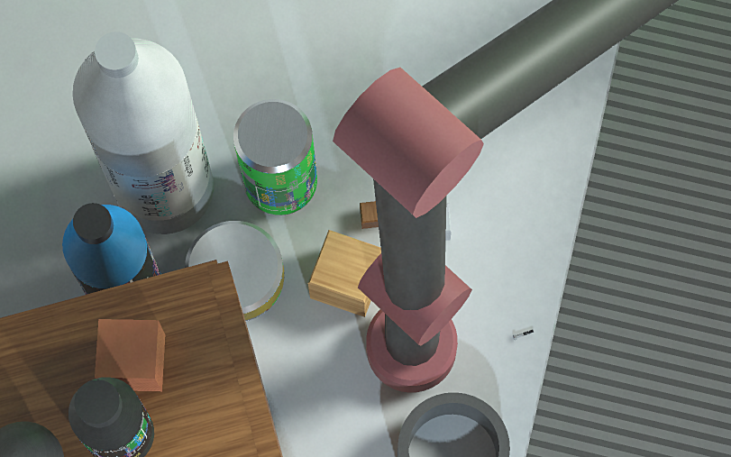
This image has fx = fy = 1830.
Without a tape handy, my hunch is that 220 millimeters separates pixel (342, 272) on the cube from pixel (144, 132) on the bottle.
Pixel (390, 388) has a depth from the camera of 1587 millimeters.
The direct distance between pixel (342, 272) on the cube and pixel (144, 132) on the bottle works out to 247 millimeters.
